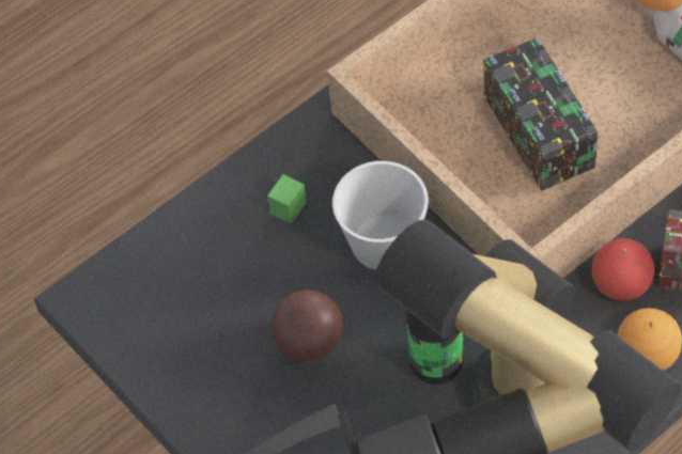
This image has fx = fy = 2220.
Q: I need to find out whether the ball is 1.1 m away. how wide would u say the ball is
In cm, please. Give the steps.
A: Distance ≈ 206.3 cm
Edge pixels: (272, 325), (342, 325)
Span in pixels = 342 − 272 = 70 px
Real span = distance × span in pixels / focal length = 206.3 × 70 / 2220 = 6.5 cm
